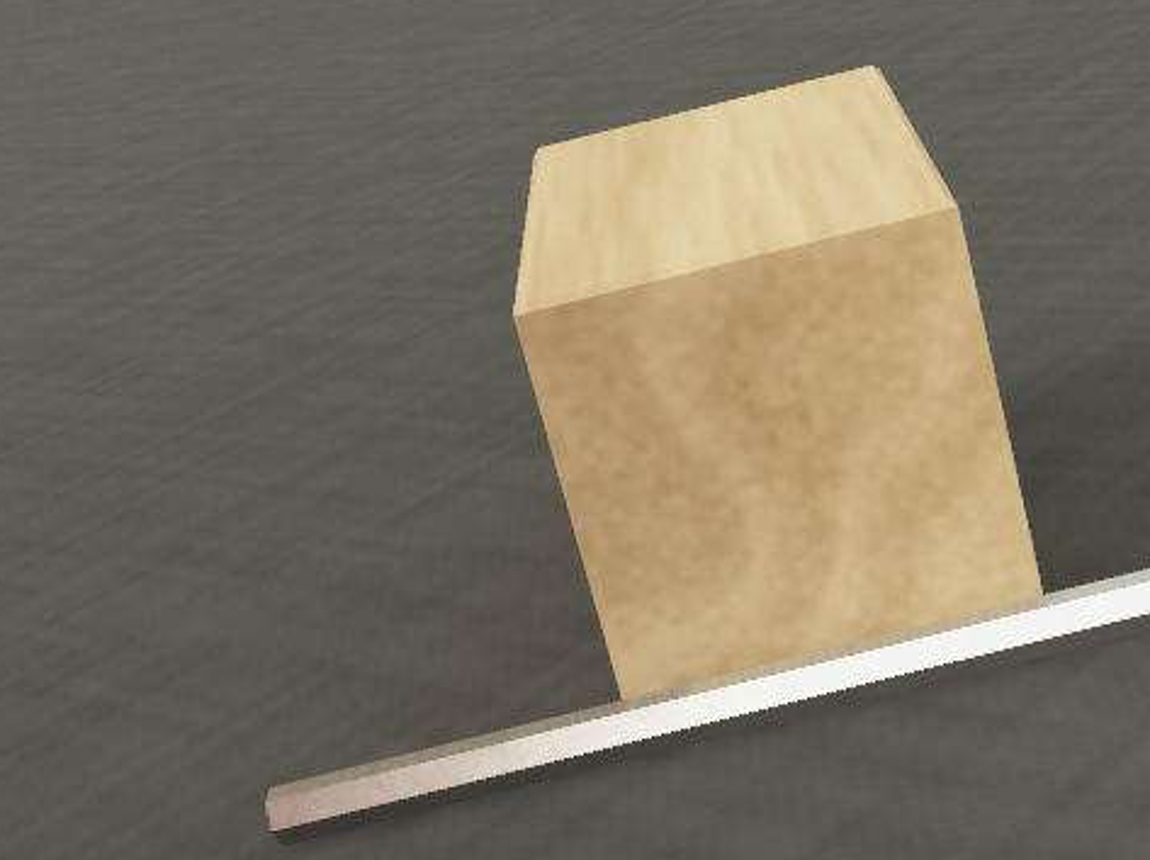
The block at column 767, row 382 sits 8.4 inches from the camera.
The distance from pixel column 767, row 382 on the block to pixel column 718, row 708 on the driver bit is 1.2 inches.
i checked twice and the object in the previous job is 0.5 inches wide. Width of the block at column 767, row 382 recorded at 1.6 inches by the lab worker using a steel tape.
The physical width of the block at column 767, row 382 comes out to 1.6 inches.
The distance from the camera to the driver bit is 8.7 inches.
